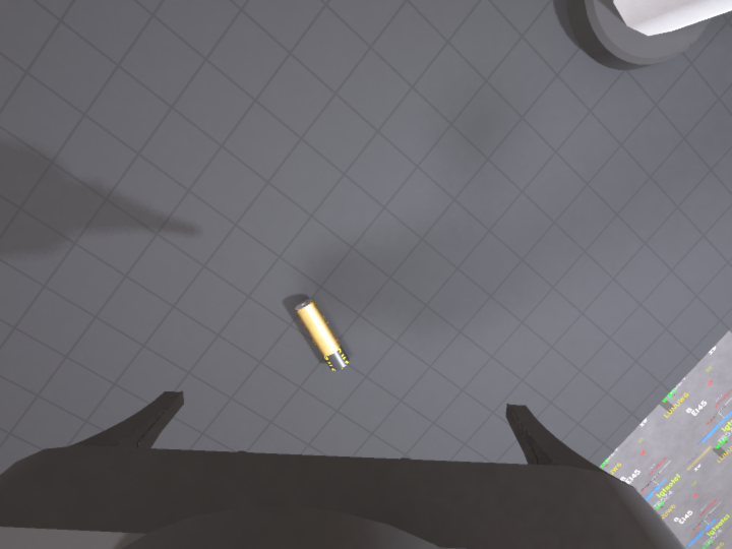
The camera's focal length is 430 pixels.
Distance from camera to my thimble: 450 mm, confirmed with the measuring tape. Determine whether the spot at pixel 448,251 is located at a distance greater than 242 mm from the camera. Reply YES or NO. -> YES
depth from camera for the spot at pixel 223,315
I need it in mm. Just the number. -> 281
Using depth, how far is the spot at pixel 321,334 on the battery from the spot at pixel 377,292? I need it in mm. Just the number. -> 47
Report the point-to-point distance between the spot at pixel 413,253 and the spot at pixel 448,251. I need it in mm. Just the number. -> 25
